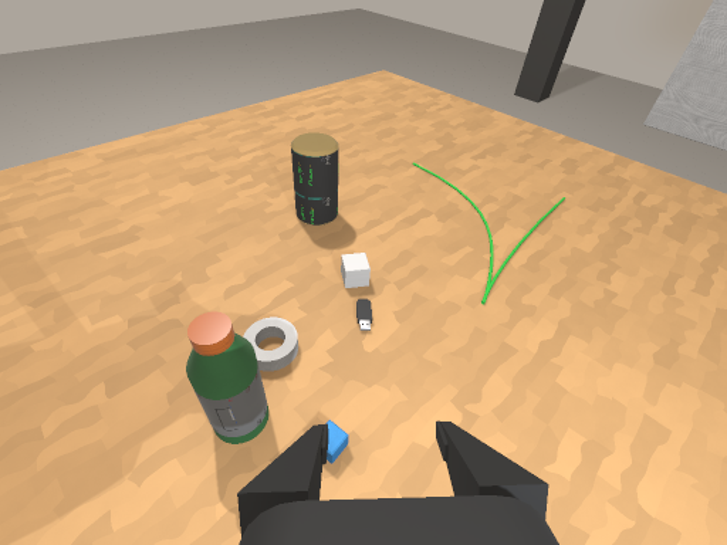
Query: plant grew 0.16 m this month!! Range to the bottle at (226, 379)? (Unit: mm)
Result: Roughly 284 millimetres
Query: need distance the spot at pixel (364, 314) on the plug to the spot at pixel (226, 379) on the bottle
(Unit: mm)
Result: Roughly 204 millimetres
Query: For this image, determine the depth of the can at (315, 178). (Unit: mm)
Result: Roughly 531 millimetres
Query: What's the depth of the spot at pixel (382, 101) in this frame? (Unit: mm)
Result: Roughly 983 millimetres
